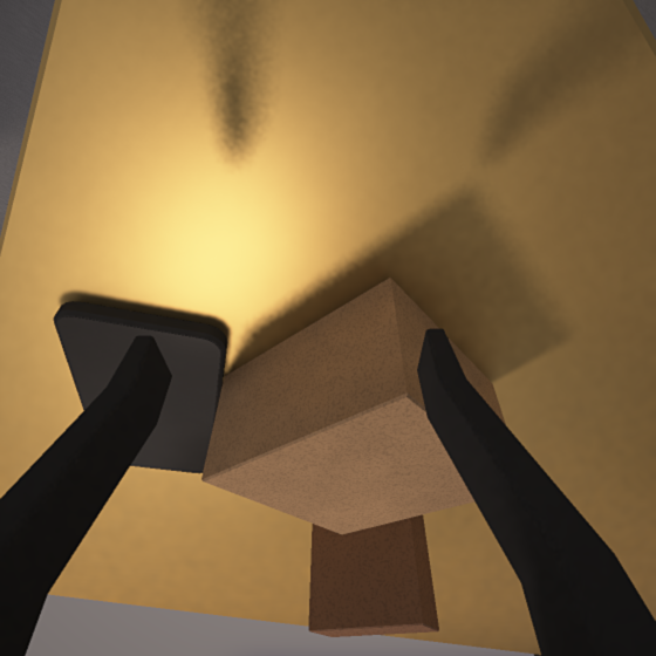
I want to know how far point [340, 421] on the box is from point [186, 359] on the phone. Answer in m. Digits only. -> 0.085
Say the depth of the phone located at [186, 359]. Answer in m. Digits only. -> 0.182
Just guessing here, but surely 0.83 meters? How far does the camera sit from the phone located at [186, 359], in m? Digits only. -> 0.182
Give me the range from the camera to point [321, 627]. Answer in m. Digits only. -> 0.285
